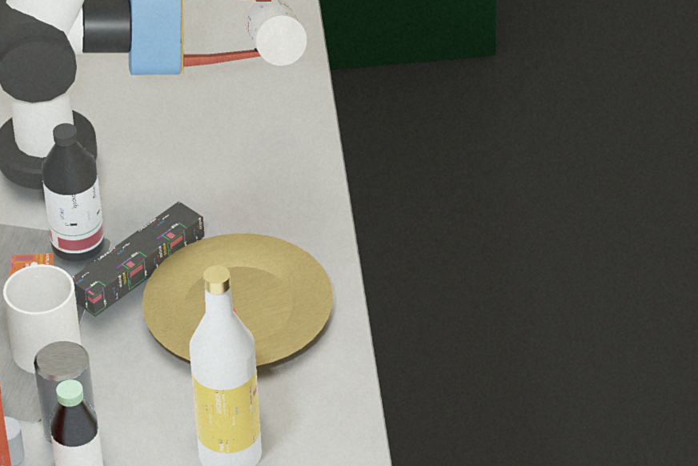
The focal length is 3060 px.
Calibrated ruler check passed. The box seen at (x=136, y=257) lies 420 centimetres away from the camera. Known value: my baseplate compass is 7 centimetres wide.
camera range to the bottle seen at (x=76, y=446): 386 centimetres.
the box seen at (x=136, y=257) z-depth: 420 centimetres.
